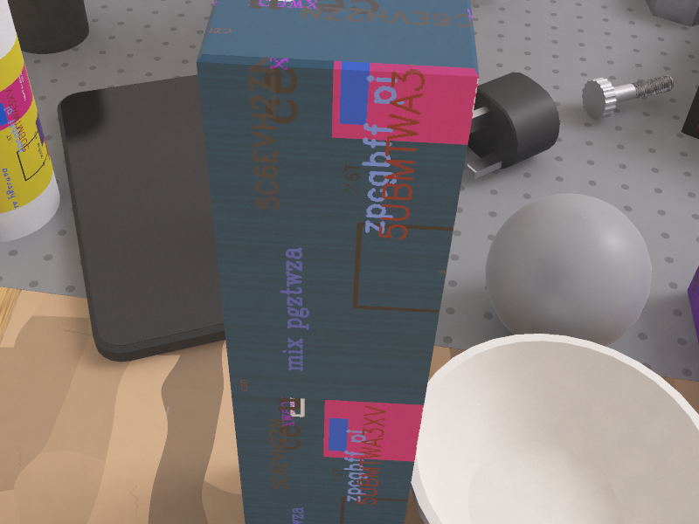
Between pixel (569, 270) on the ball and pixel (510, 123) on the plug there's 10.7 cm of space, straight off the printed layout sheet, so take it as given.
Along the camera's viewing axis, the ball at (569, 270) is 27.8 cm out.
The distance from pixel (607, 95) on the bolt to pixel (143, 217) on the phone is 21.8 cm.
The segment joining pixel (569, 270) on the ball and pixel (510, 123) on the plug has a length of 10.7 cm.
